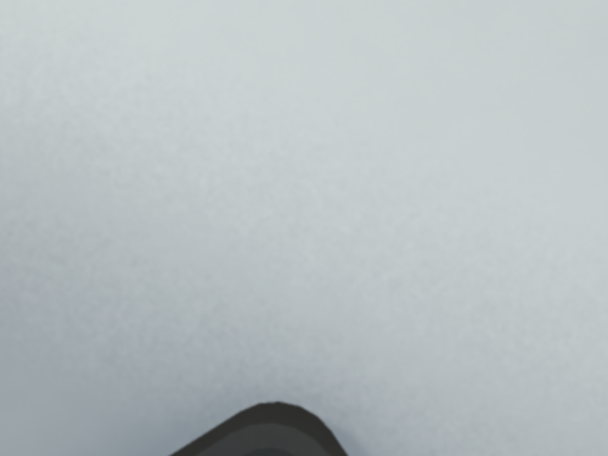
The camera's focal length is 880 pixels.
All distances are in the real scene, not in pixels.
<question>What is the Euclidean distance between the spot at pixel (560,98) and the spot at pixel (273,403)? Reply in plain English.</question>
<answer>In the real scene, the spot at pixel (560,98) and the spot at pixel (273,403) are separated by 8.1 centimetres, point to point.</answer>
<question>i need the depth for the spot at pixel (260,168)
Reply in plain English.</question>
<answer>The camera sees the spot at pixel (260,168) at a depth of 17.1 centimetres.</answer>
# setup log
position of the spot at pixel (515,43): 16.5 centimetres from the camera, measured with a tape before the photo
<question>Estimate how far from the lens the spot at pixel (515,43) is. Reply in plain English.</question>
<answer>The depth of the spot at pixel (515,43) is 16.5 centimetres.</answer>
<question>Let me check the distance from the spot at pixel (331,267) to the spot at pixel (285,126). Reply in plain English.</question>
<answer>Going straight from the spot at pixel (331,267) to the spot at pixel (285,126) covers 2.9 centimetres.</answer>
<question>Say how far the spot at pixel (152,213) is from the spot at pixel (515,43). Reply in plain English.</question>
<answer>The straight-line distance between the spot at pixel (152,213) and the spot at pixel (515,43) is 7.7 centimetres.</answer>
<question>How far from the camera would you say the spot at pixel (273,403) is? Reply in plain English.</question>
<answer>The distance from the camera to the spot at pixel (273,403) is 17.5 centimetres.</answer>
